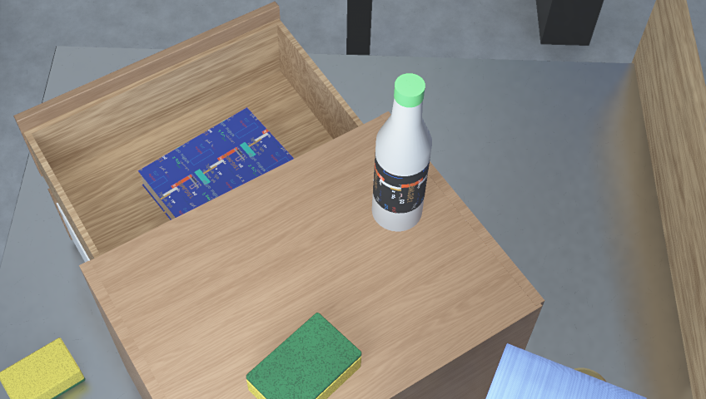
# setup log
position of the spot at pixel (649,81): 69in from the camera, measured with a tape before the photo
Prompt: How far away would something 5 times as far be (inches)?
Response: 345in

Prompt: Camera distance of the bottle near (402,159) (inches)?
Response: 44.3in

